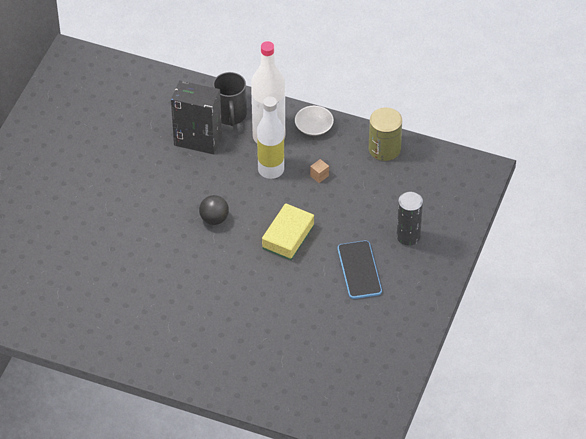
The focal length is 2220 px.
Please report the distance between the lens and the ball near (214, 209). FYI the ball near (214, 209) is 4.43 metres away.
4.43 metres

